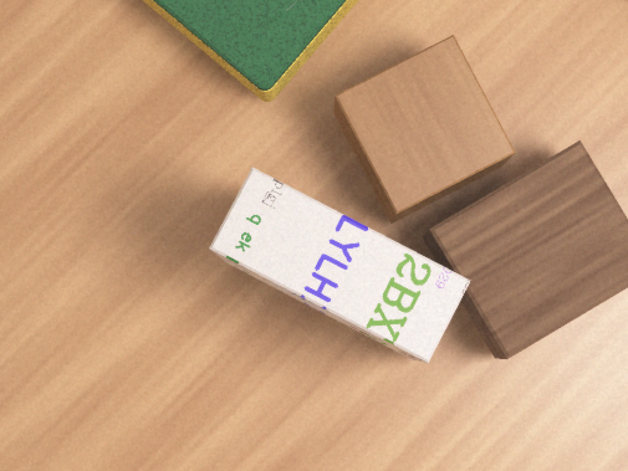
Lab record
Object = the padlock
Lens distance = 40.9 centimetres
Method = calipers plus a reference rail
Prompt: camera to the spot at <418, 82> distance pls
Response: 51.6 centimetres

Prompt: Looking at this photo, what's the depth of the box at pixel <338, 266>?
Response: 47.1 centimetres

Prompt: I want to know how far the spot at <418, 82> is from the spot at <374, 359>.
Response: 10.3 centimetres

